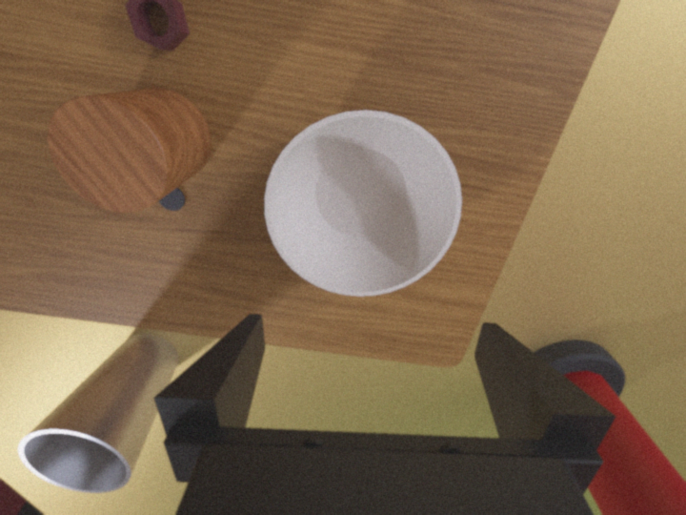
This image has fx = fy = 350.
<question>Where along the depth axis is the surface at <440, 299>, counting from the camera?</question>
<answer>Its depth is about 0.291 m.</answer>
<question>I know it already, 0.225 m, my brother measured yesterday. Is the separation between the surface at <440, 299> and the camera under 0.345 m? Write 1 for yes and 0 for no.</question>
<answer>1</answer>
